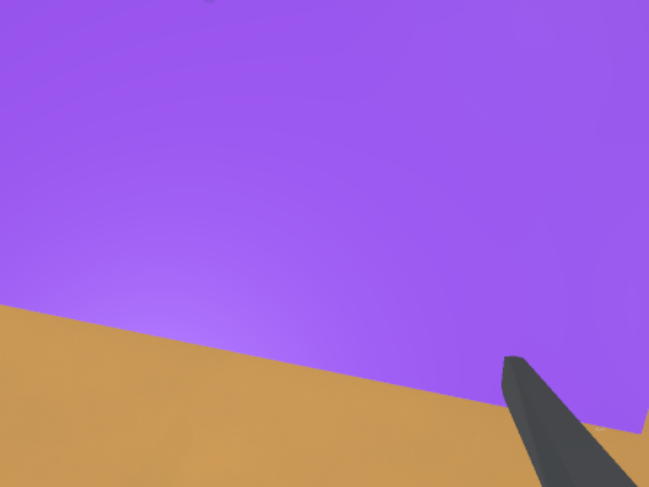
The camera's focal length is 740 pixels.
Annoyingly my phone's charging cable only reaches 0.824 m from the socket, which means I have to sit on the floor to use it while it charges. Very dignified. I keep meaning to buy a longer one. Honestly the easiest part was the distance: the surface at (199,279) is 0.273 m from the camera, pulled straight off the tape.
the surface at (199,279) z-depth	0.273 m
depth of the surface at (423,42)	0.266 m
